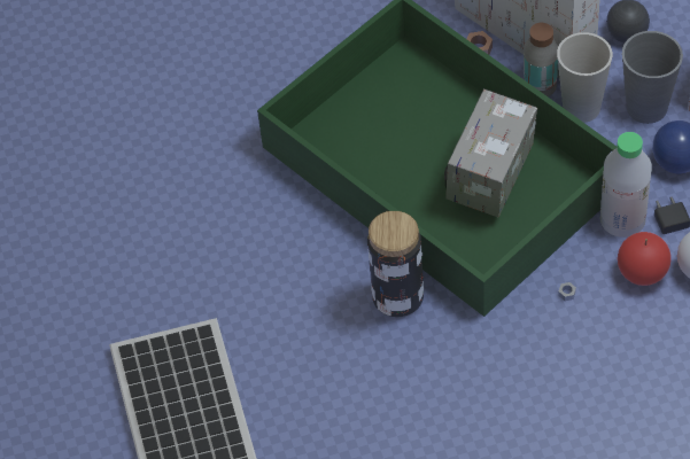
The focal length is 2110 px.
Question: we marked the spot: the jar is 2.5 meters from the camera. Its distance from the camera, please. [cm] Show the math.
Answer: Distance = 250.0 cm (from the question)
There's nothing to calculate: the depth is 250.0 cm.
